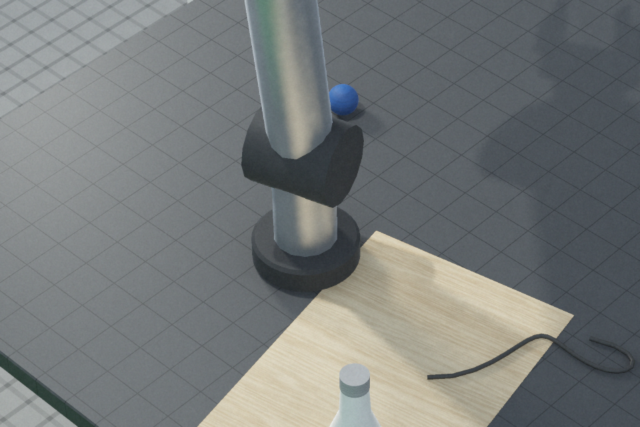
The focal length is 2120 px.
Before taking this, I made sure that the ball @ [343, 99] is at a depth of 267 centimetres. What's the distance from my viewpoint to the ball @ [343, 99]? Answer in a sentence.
The ball @ [343, 99] sits 267 centimetres from the camera.
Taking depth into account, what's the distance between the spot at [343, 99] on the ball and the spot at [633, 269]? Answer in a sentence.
The direct distance between the spot at [343, 99] on the ball and the spot at [633, 269] works out to 44 centimetres.
